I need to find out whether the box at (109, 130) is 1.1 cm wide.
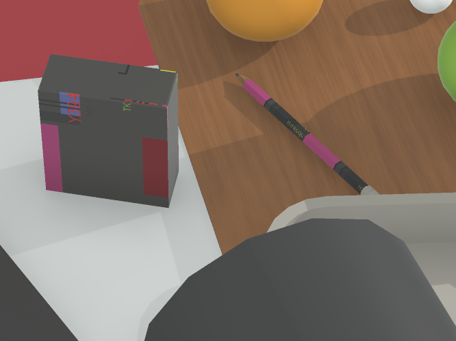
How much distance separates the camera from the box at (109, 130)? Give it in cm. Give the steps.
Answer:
Real size ≈ 7.8 cm
Edges: (40, 121), (178, 140)
Size in the image = √((178 − 40)² + (140 − 121)²) = 139 px
Focal length ≈ 2070 px
Distance = focal length × real size / size in the image = 2070 × 7.8 / 139 = 116.2 cm
